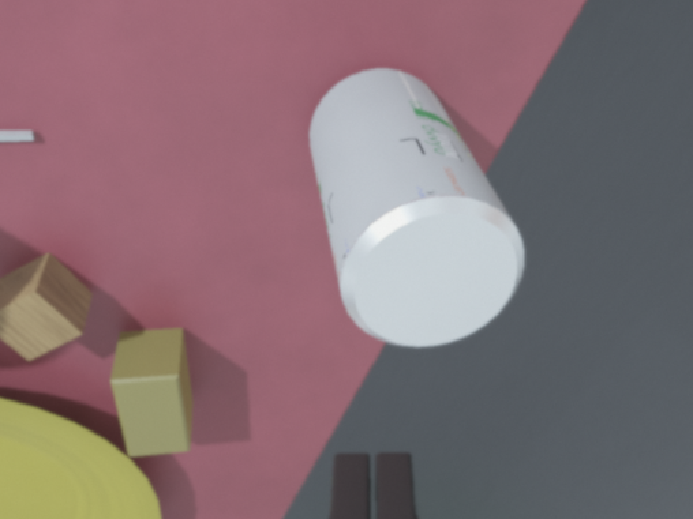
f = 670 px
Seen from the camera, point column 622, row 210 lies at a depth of 153.9 centimetres.
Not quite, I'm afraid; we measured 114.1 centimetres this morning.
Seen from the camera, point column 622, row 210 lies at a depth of 114.1 centimetres.
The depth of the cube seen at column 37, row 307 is 24.1 centimetres.
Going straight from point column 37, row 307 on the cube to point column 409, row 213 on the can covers 14.9 centimetres.
